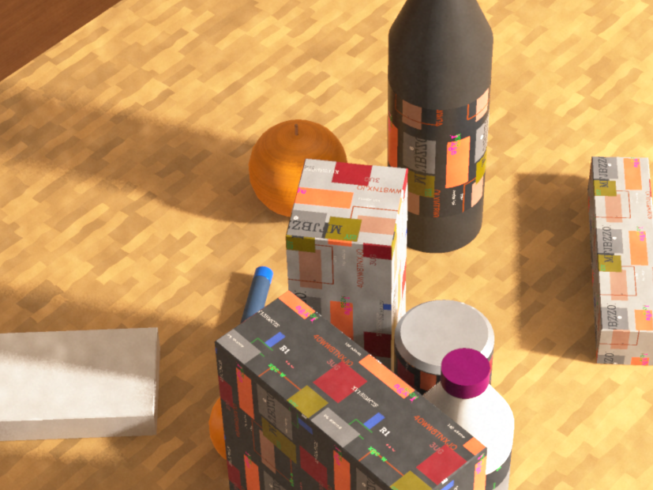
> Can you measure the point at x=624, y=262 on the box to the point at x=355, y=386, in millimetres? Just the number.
364
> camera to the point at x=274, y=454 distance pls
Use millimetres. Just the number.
1078
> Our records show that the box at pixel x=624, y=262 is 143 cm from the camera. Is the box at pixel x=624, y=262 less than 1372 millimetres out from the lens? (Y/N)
N
